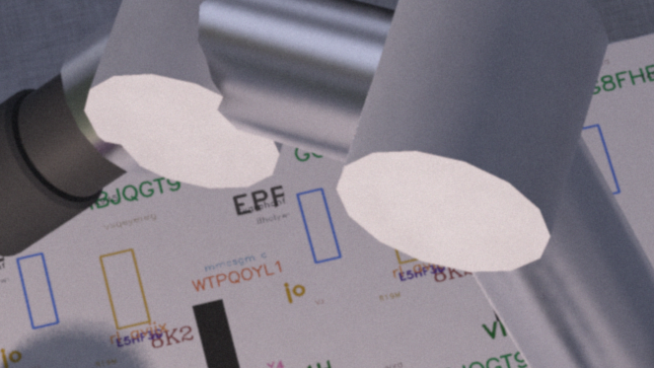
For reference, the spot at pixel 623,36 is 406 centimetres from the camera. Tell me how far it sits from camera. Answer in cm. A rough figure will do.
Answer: From what you told me, 406 centimetres.
